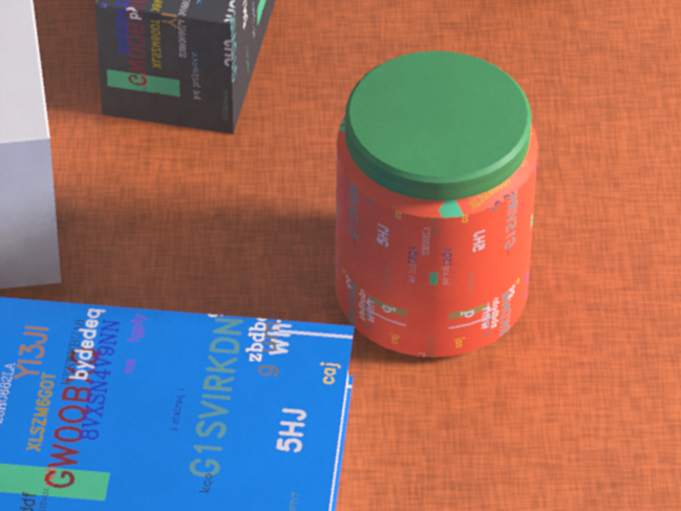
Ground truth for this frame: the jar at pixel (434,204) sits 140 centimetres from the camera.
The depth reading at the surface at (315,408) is 141 centimetres.
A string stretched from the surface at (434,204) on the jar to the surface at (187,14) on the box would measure 17 centimetres.
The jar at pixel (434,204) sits 140 centimetres from the camera.
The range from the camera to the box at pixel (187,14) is 151 centimetres.
